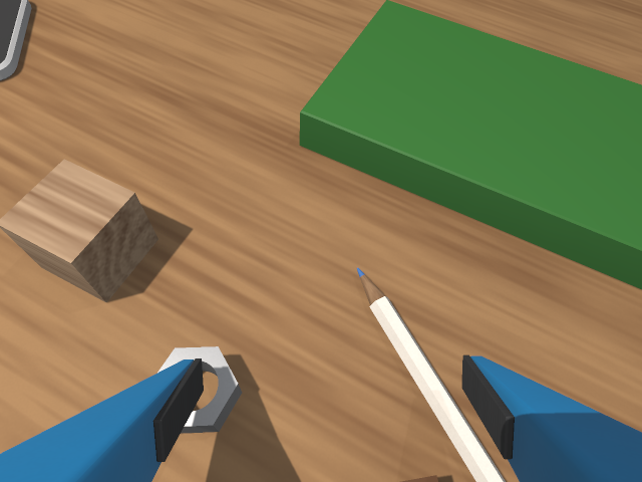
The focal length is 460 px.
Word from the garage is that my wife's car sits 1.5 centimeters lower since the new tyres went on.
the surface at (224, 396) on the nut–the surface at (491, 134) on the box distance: 15.5 centimeters
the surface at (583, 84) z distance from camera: 22.4 centimeters
